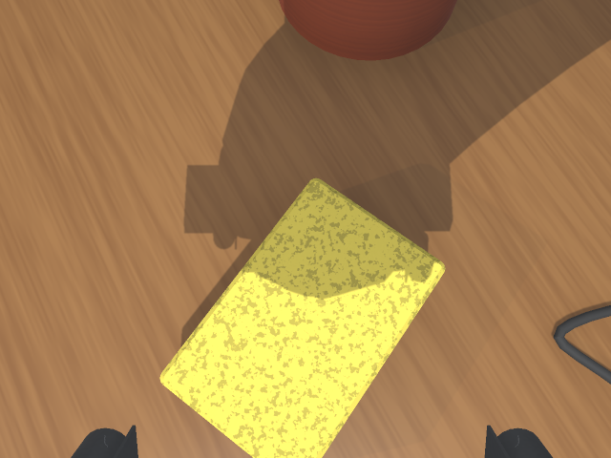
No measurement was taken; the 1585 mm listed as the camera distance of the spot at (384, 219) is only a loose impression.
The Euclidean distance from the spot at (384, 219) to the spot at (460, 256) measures 38 mm.
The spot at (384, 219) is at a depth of 223 mm.
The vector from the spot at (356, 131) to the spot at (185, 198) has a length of 88 mm.
